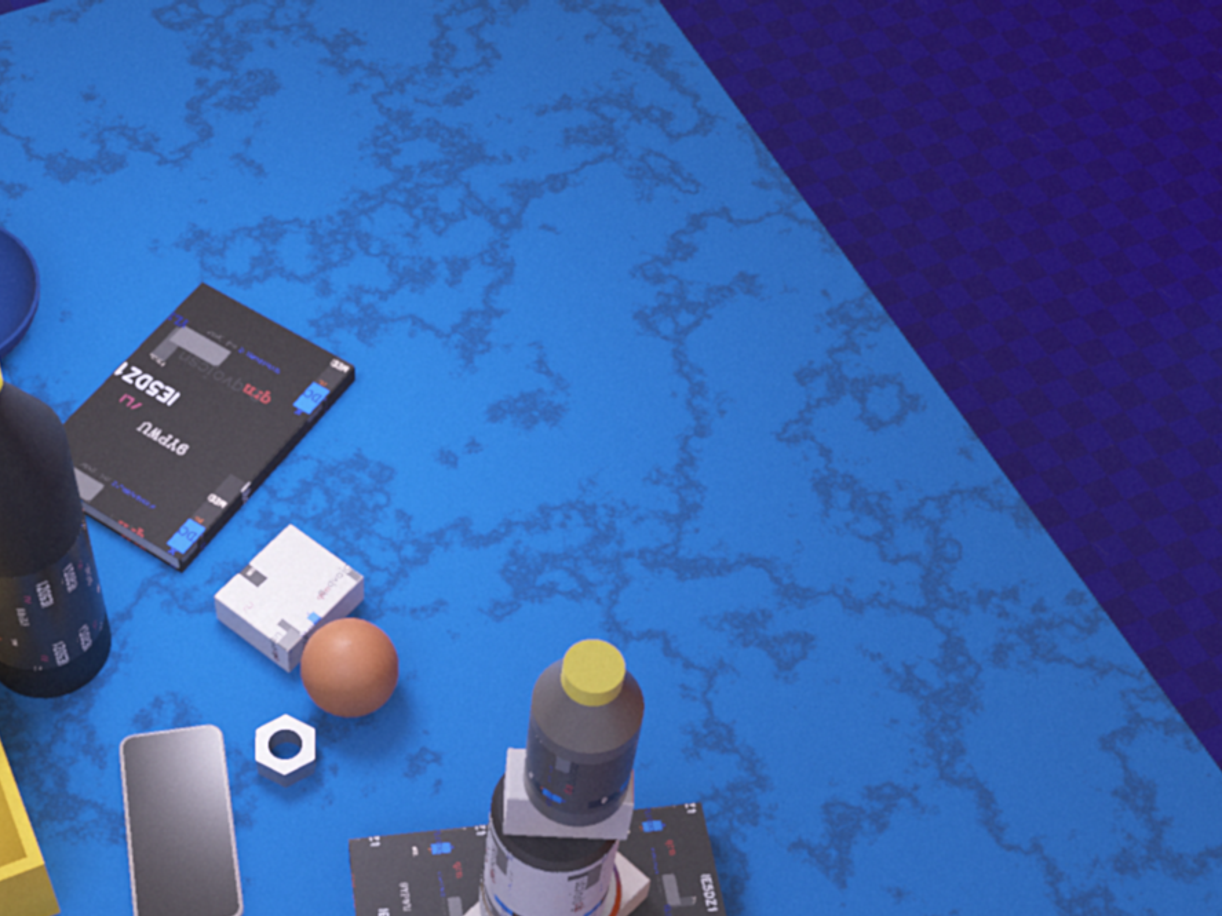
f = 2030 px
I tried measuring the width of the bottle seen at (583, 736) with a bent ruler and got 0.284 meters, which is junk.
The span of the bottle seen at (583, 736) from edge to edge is 0.054 meters.
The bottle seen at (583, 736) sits 0.999 meters from the camera.
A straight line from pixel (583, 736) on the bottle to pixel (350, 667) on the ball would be 0.362 meters long.
